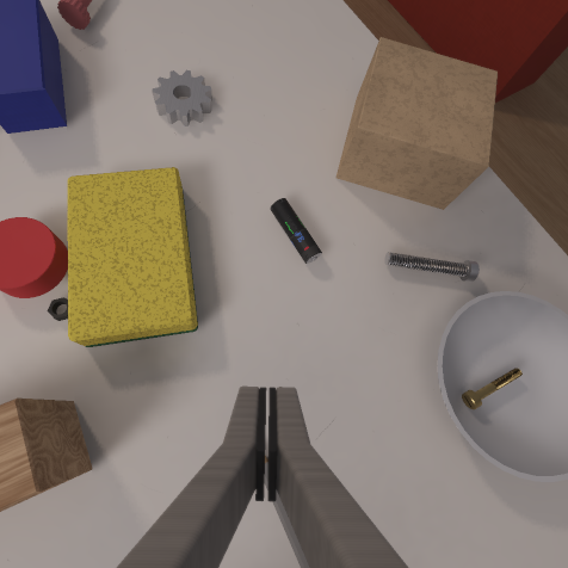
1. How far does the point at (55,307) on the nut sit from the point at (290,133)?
Roughly 22 centimetres.
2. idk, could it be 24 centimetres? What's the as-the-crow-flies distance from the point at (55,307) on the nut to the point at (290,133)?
Roughly 22 centimetres.
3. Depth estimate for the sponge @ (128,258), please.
Approximately 23.6 centimetres.
